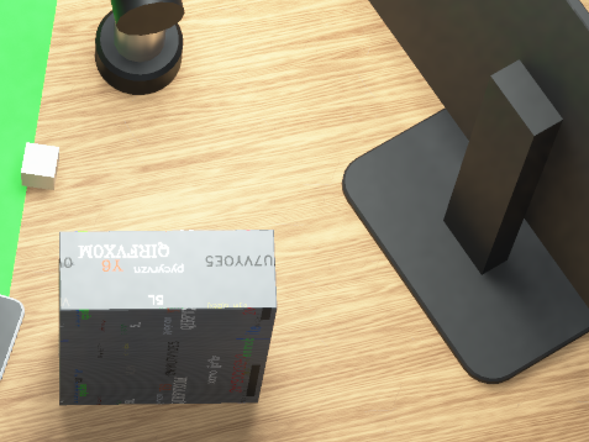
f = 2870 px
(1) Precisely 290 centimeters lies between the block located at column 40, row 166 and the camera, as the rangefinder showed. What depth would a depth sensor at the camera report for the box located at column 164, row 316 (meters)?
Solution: ~2.62 metres
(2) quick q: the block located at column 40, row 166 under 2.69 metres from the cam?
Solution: no
